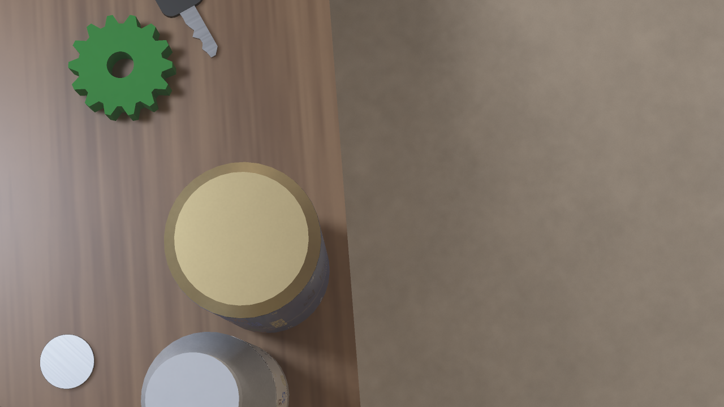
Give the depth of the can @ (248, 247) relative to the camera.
47 cm
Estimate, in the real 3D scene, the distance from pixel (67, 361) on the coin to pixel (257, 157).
11.9 cm
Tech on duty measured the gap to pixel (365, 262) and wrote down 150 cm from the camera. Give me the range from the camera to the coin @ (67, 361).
63.2 cm
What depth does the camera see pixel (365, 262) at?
150 cm
